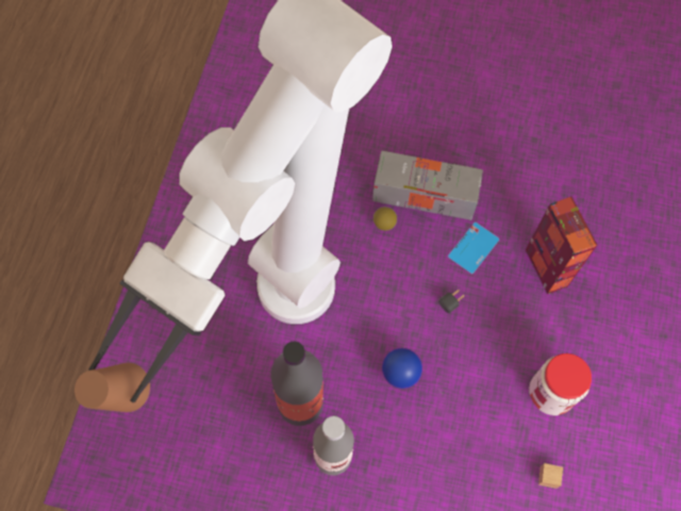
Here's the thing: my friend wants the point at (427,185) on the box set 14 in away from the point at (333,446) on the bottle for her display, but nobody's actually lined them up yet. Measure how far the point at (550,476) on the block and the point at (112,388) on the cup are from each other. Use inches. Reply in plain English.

Measured point to point, the point at (550,476) on the block and the point at (112,388) on the cup are 27.8 in apart.

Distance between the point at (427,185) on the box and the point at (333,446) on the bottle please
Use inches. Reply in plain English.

The 3D distance between the point at (427,185) on the box and the point at (333,446) on the bottle comes to 20.1 in.

